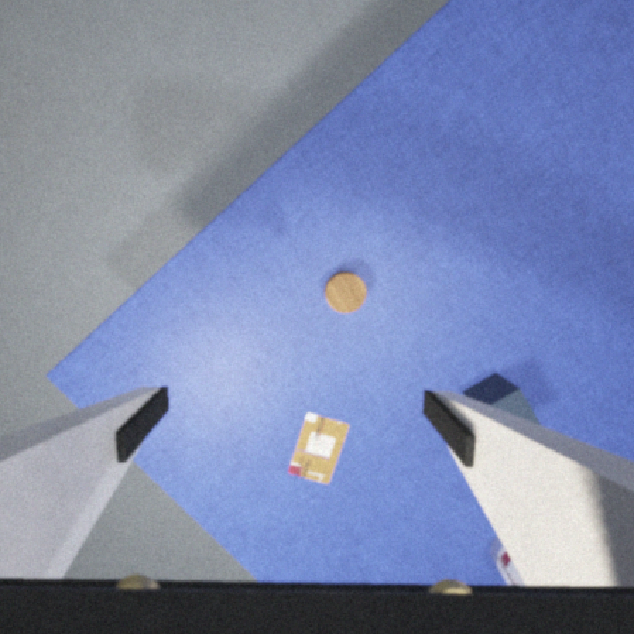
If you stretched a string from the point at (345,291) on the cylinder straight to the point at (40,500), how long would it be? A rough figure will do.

0.32 m

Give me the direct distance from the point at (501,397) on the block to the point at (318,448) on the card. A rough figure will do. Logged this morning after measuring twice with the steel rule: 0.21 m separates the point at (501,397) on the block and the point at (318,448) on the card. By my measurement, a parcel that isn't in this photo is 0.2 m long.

0.21 m

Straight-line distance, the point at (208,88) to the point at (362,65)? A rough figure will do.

0.47 m

